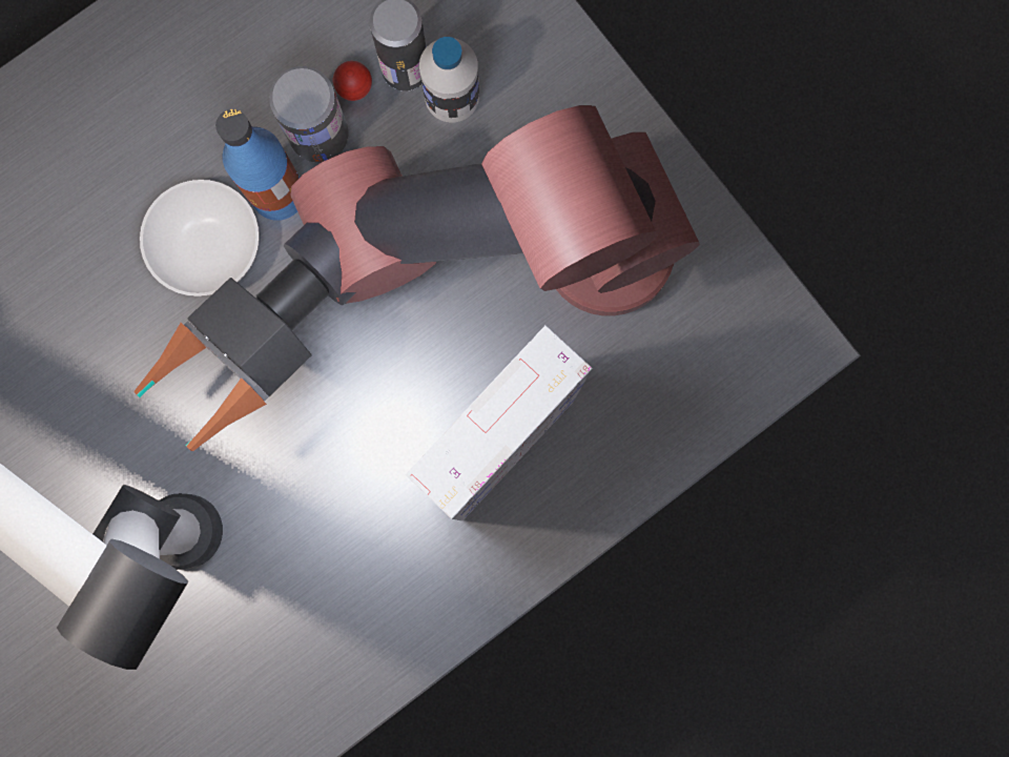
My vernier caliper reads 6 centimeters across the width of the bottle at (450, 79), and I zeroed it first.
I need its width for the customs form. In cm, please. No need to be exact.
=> 6 centimeters.
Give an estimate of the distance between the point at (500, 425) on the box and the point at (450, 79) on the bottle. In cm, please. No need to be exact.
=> ~42 centimeters.
